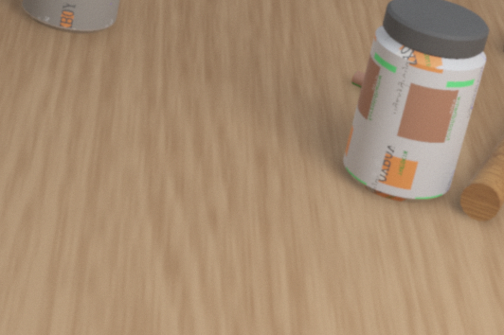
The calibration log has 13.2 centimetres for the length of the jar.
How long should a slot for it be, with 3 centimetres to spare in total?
16.2 centimetres.
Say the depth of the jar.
About 105.7 centimetres.
